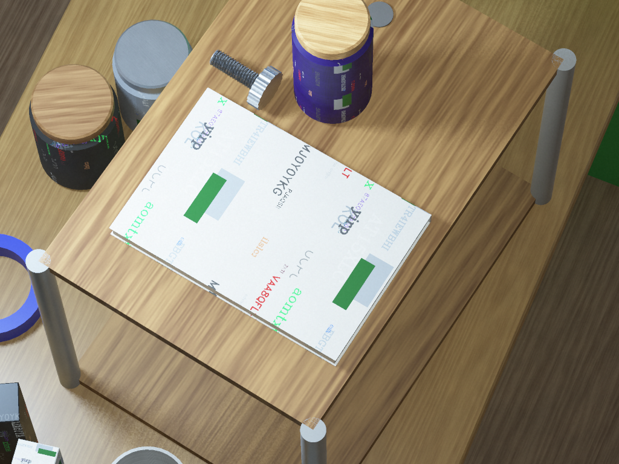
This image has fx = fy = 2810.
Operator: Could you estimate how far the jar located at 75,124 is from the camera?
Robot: 2.64 m
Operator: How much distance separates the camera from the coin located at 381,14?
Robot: 2.47 m
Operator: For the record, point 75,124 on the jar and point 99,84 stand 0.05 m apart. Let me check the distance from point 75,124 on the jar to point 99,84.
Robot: 0.05 m
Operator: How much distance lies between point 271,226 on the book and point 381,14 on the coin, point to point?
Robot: 0.24 m
